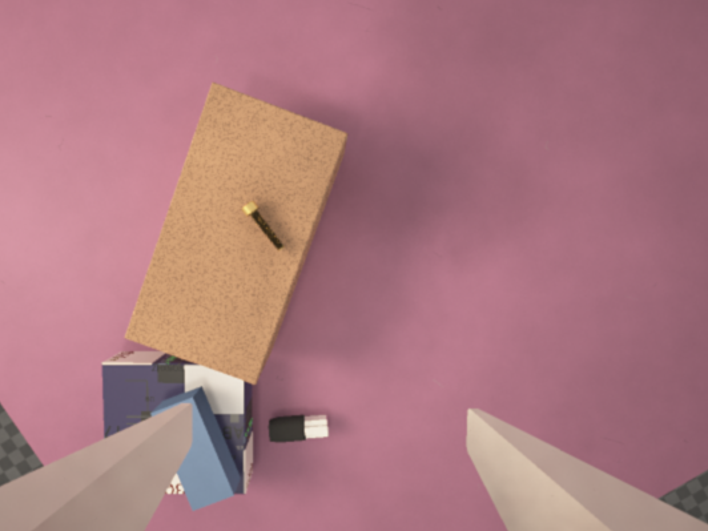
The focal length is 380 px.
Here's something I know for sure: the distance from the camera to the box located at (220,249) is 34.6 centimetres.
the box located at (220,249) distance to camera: 34.6 centimetres
